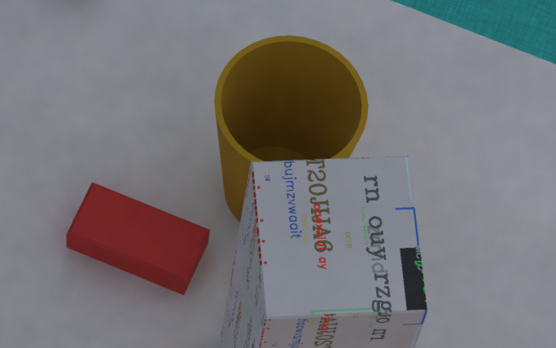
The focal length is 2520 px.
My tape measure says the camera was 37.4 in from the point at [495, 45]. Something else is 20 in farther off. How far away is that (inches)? 57.4 in.
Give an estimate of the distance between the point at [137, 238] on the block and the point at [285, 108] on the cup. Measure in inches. Approx. 2.8 in.
